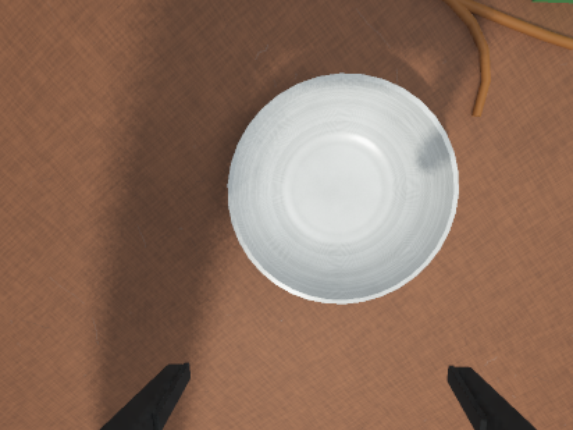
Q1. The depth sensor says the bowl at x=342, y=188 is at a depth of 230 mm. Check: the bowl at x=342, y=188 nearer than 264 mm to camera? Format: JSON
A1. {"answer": true}

